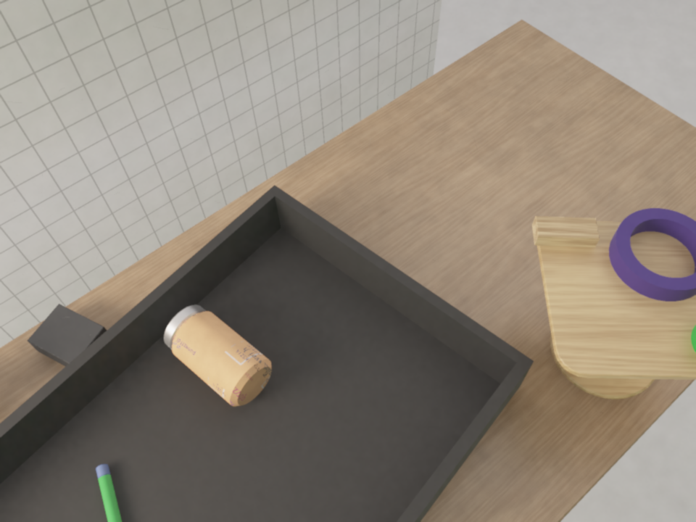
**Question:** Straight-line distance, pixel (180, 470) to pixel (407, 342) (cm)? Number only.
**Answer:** 31

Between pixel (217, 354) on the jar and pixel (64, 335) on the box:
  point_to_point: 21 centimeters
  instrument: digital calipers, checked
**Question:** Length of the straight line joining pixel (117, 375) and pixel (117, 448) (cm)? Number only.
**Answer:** 9

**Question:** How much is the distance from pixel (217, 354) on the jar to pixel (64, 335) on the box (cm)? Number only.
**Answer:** 21

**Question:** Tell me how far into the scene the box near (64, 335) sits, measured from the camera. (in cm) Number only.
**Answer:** 78

